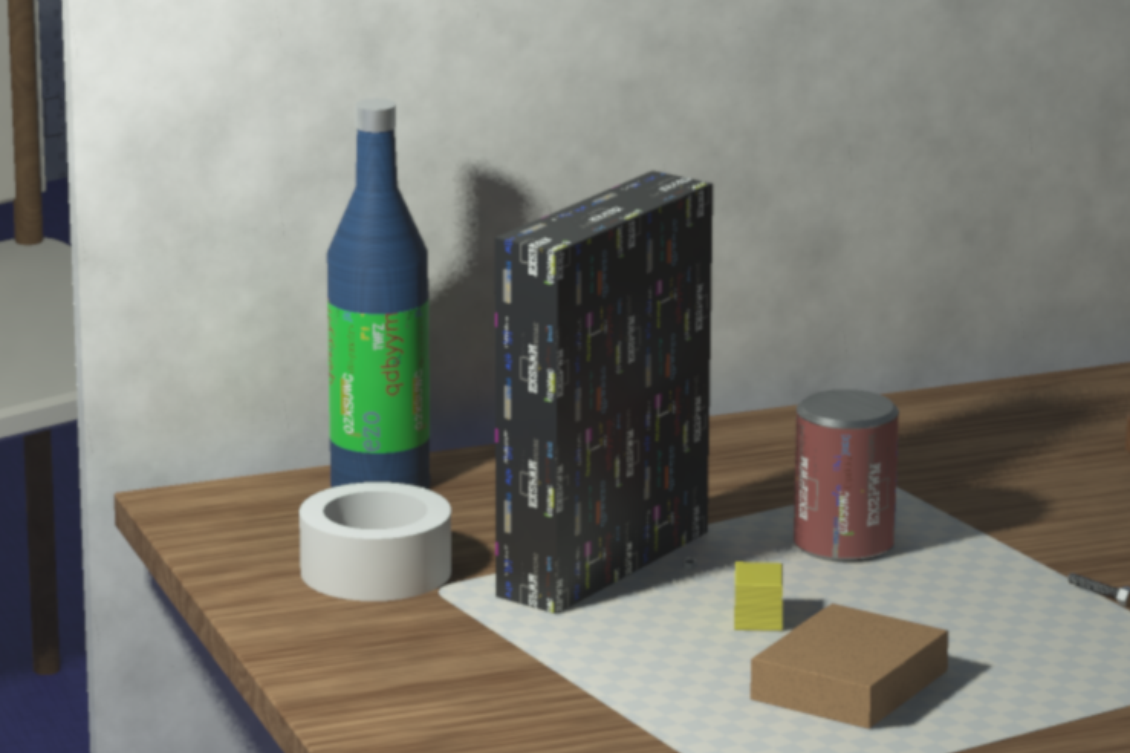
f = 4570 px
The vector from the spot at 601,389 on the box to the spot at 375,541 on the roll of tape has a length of 0.19 m.
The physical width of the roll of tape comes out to 0.11 m.
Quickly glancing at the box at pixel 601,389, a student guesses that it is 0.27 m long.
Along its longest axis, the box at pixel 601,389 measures 0.29 m.
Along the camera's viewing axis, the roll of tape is 3.26 m out.
